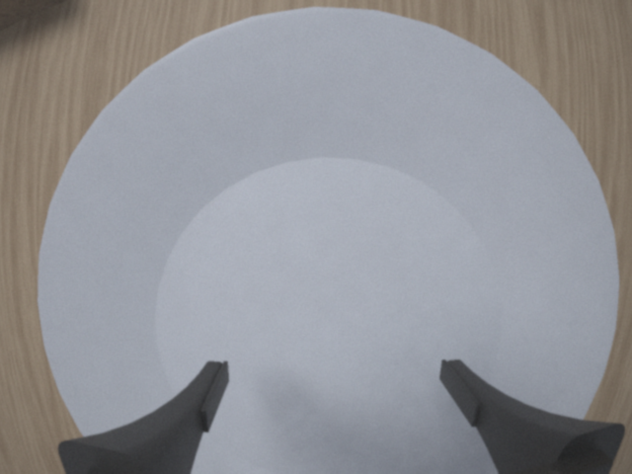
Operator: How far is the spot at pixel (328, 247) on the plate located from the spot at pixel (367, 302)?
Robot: 0.028 metres
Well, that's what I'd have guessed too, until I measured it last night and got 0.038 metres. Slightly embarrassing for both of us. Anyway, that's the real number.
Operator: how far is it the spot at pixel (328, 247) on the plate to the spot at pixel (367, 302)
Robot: 0.038 metres
